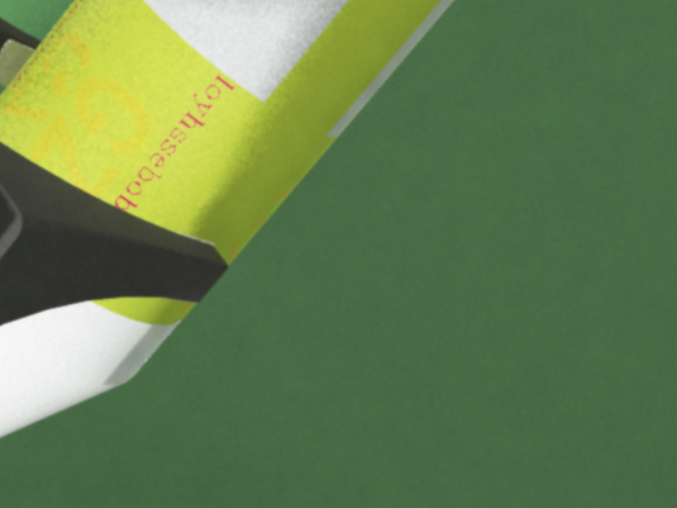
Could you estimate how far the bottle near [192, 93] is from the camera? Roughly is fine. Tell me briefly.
Estimated at 9 in.

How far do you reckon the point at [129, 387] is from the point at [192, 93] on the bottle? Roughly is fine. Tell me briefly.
Around 46 in.

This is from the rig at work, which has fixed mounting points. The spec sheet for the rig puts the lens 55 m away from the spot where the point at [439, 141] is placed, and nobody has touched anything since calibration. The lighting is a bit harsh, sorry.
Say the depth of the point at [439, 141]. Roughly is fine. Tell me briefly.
It looks closer to 55 in, so I'd double-check that 55 m.

